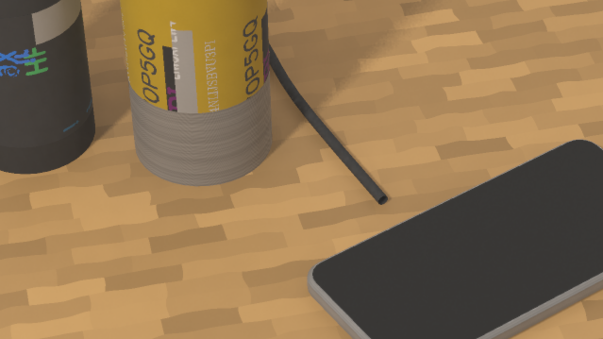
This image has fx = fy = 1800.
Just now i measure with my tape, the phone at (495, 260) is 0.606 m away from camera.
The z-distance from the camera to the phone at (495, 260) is 0.606 m.
